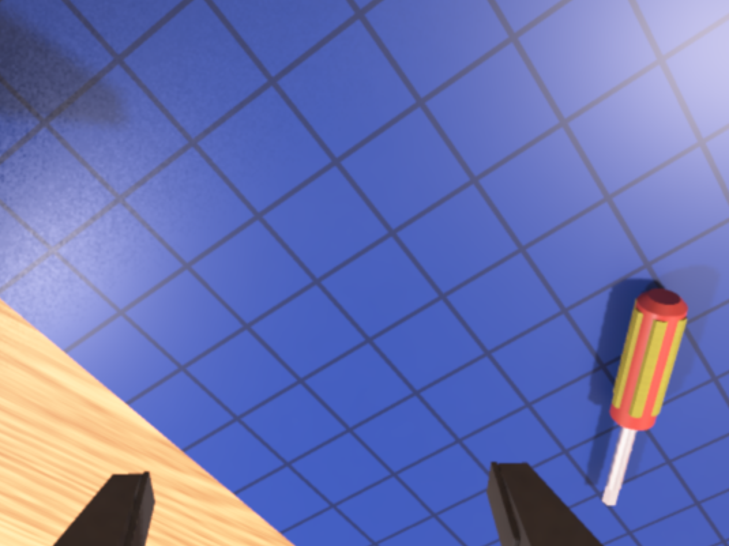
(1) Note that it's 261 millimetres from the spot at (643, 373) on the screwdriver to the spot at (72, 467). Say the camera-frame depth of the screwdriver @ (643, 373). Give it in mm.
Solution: 300
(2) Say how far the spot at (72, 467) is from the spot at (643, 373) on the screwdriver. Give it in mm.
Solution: 261
